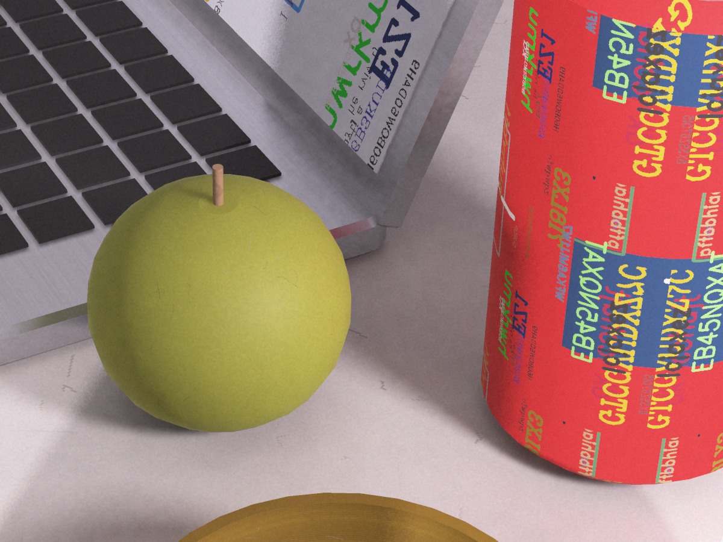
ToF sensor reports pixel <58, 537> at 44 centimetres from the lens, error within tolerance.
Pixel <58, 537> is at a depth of 44 centimetres.
